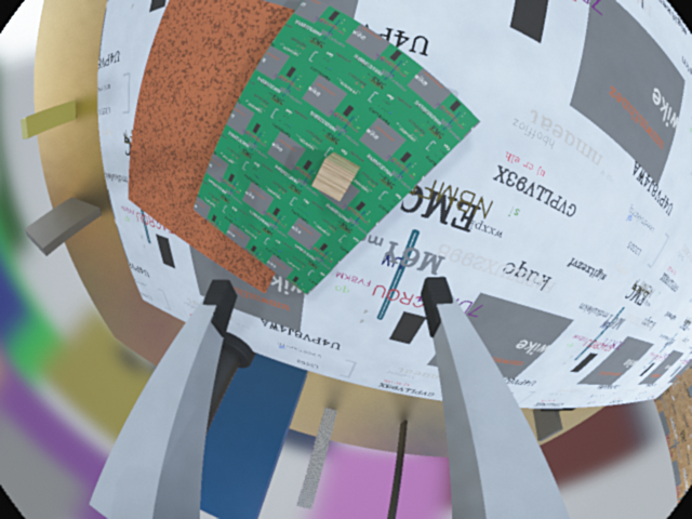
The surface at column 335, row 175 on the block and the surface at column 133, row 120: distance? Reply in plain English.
Measured in 3D, the distance from the surface at column 335, row 175 on the block to the surface at column 133, row 120 is 29.1 cm.
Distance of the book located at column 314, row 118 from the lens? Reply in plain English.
The scene depth at the book located at column 314, row 118 is 17.8 cm.
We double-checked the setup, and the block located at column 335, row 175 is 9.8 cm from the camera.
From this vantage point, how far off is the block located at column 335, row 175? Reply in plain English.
Seen from the camera, the block located at column 335, row 175 lies at a depth of 9.8 cm.
